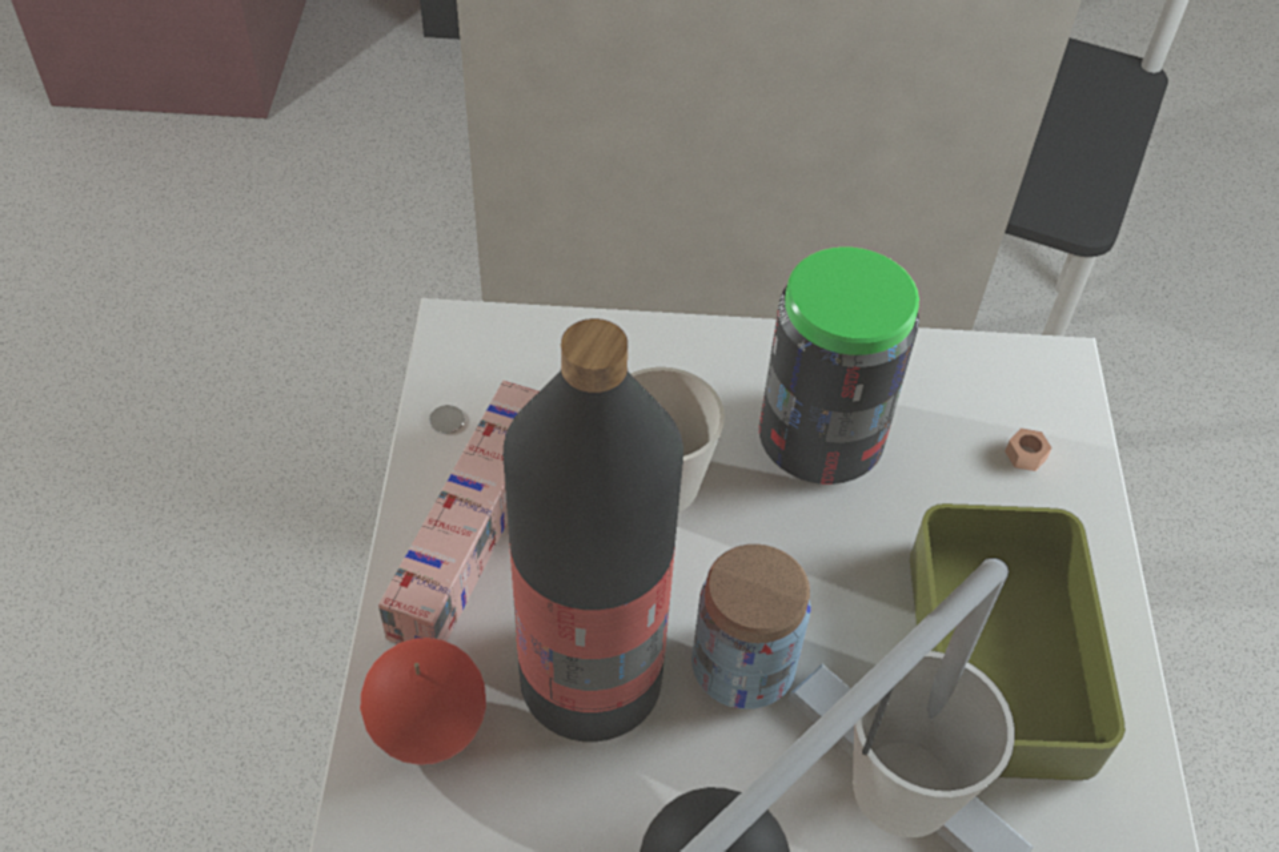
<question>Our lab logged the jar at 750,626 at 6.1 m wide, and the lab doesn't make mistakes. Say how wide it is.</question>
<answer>I think there's been a mix-up: it looks like 6.1 centimeters, not 6.1 m.</answer>
